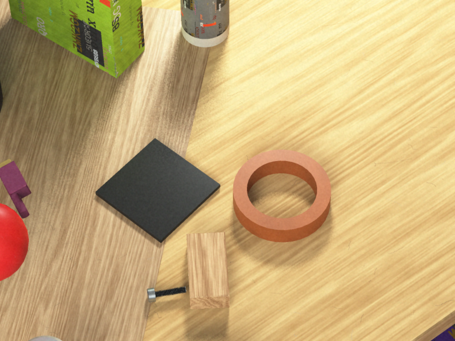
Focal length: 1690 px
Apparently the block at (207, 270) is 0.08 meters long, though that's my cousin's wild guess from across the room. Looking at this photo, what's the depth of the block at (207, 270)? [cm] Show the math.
Real size: about 8.3 cm
Edge pixels: (206, 233), (210, 308)
Size in the image = sqrt((210 - 206)^2 + (308 - 233)^2) = 75 px
Distance = focal length * real size / size in the image = 1690 * 8.3 / 75 = 187.0 cm
